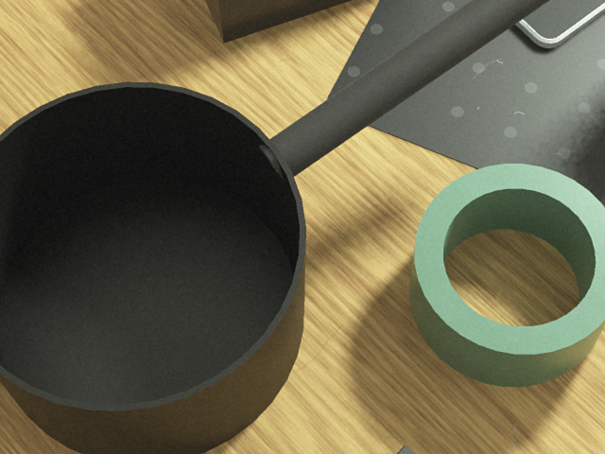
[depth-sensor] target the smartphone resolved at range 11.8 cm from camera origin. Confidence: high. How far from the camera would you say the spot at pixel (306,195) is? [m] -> 0.738 meters, roughly.
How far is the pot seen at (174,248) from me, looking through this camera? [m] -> That's 0.721 meters.
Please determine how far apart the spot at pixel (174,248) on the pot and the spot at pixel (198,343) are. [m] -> ~0.057 meters
